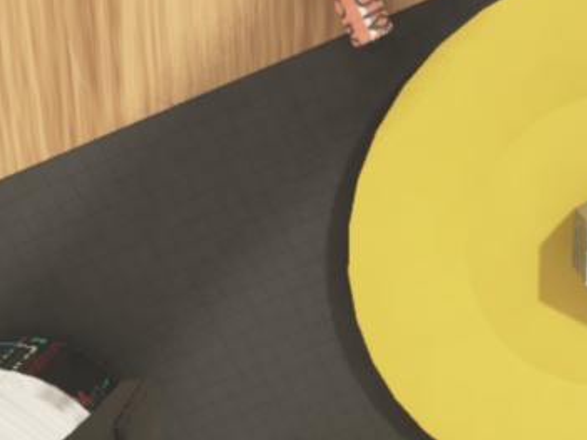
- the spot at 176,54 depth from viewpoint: 261 mm
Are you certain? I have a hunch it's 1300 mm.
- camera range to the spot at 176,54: 261 mm
